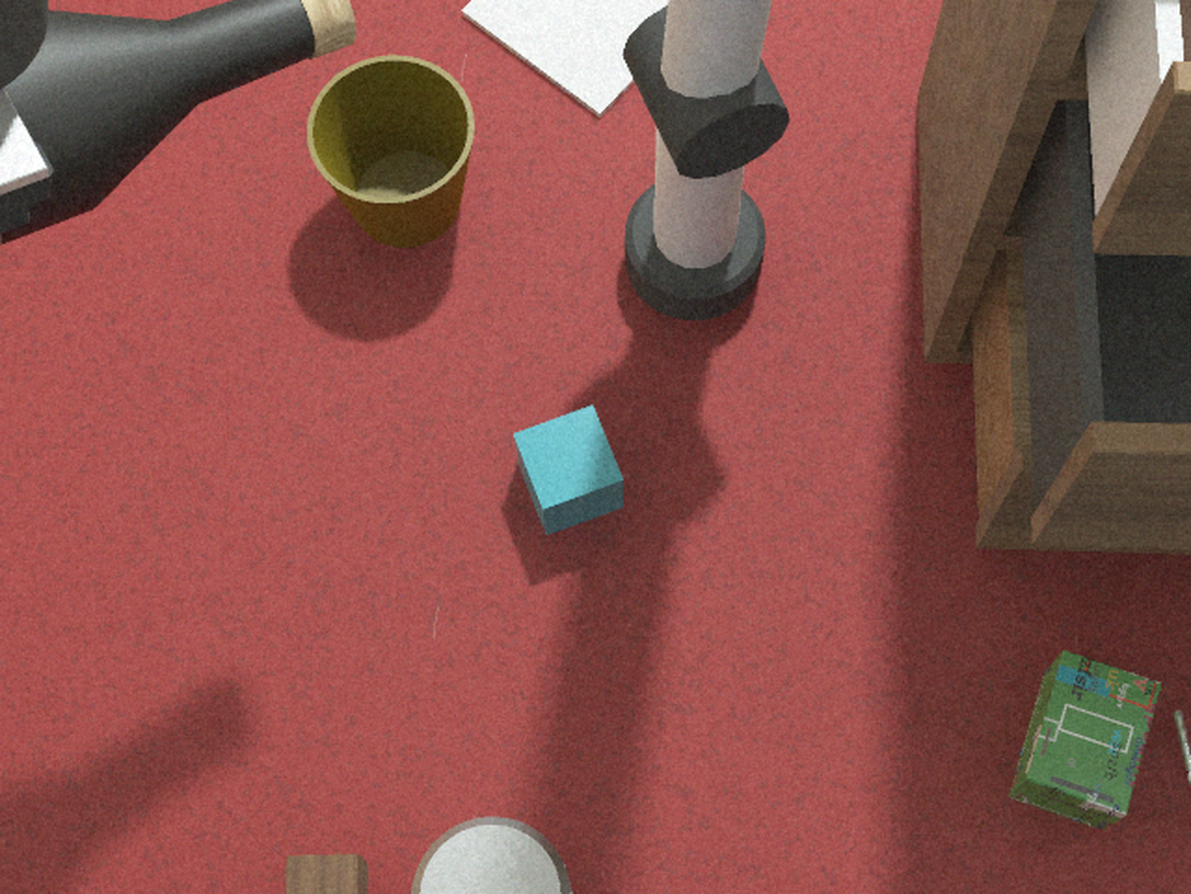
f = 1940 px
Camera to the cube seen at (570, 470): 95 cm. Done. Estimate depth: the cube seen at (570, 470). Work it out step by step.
Distance from the camera = 95.0 cm, as given
There's nothing to calculate: the depth is 95.0 cm.
